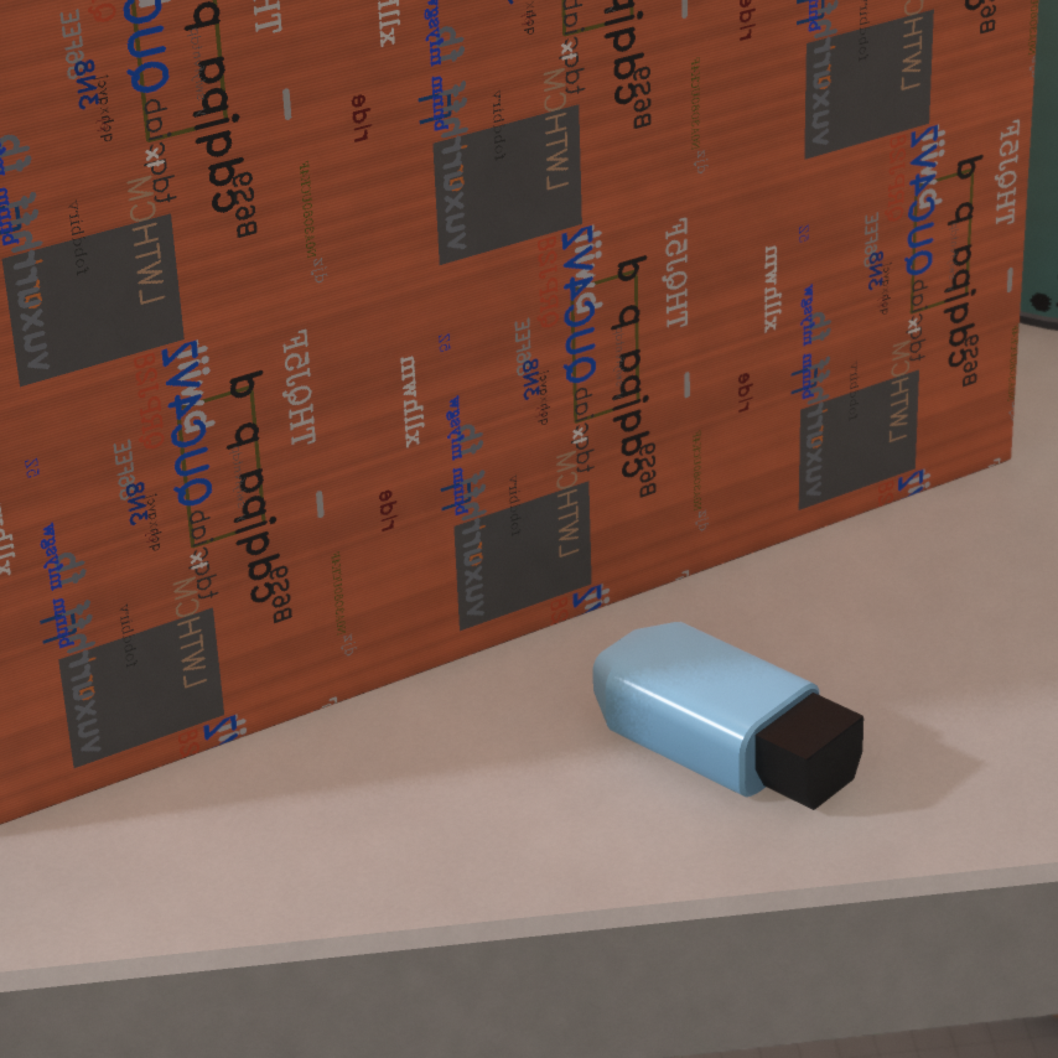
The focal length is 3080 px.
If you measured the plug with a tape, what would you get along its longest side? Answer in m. 0.045 metres.
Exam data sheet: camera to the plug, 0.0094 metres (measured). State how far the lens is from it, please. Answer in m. It looks closer to 0.463 metres, so I'd double-check that 0.0094 metres.
